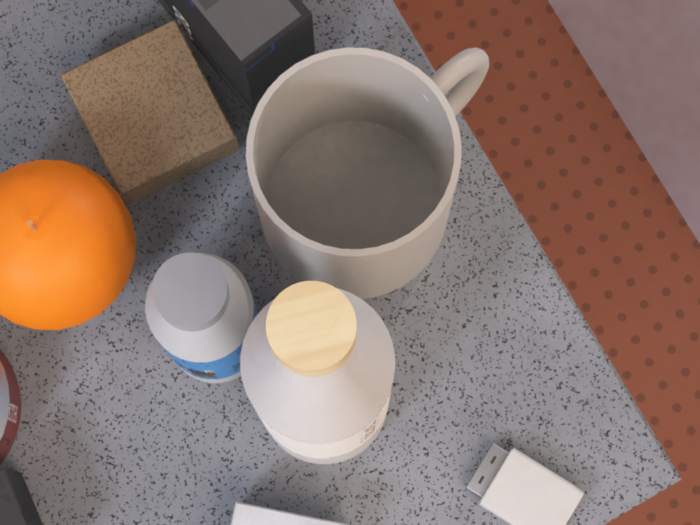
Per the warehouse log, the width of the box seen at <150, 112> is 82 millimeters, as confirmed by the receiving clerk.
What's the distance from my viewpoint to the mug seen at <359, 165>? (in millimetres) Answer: 1059 millimeters
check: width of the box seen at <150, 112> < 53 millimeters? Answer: no
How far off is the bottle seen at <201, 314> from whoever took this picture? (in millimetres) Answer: 872 millimeters
